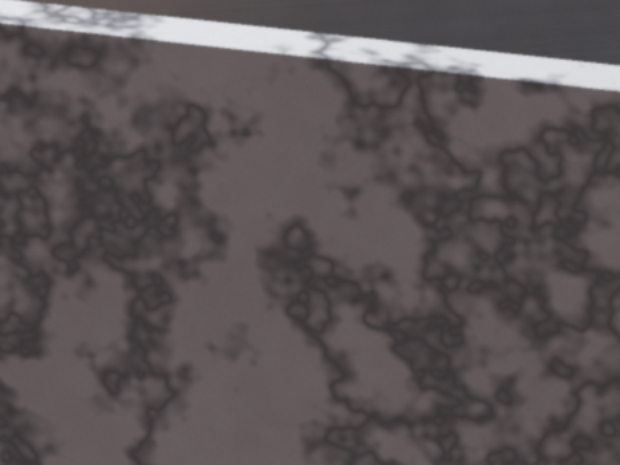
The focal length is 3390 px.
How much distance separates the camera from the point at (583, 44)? I'd say 1531mm.
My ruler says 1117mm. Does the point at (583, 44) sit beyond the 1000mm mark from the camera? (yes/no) yes
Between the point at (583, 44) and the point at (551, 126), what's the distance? It comes to 398mm.
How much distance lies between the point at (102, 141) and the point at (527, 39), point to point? Straight line: 384mm.
